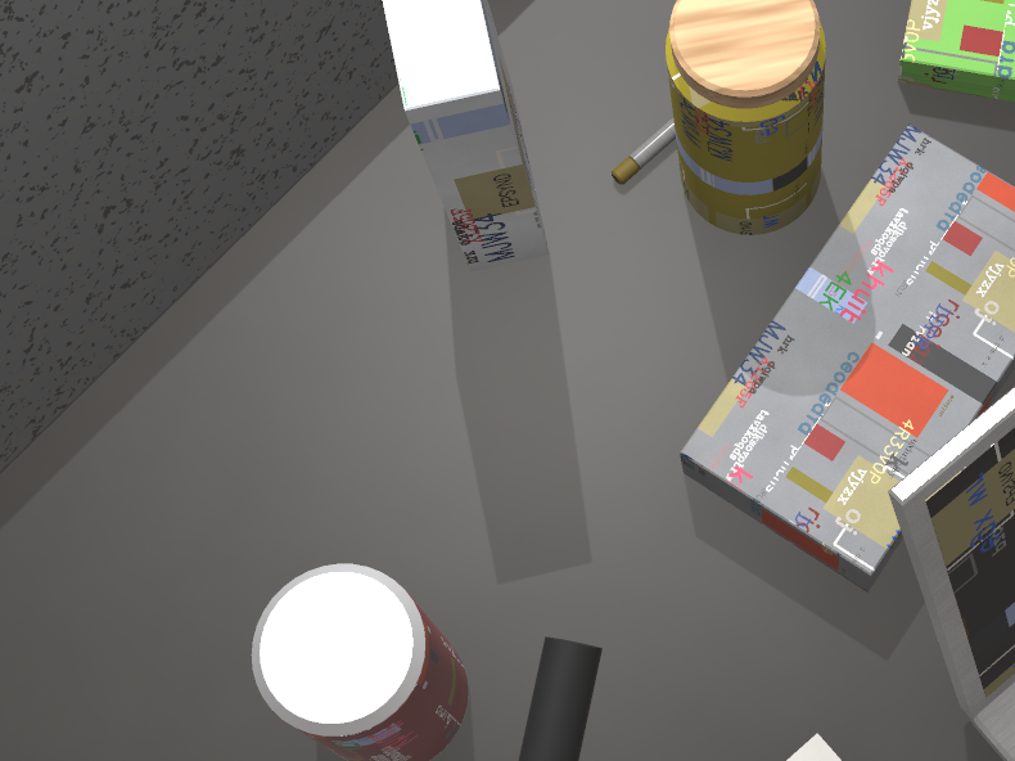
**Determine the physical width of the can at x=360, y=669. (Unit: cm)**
6.3cm

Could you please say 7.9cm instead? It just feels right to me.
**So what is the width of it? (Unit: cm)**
6.3cm

